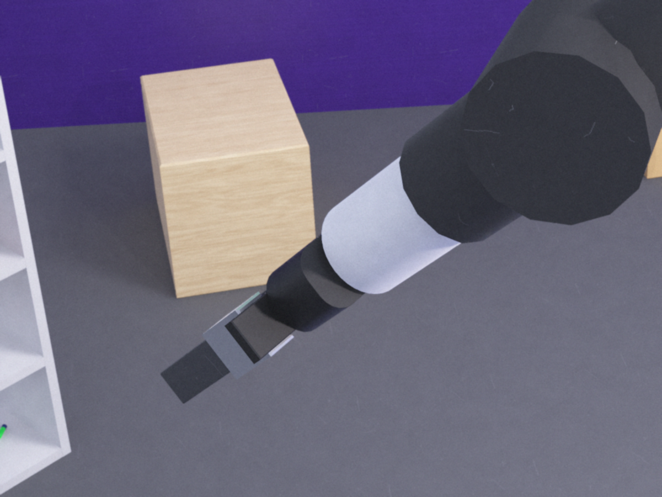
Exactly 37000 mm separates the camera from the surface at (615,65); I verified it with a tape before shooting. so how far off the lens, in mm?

I think there's been a mix-up: it looks like 463 mm, not 37000 mm.

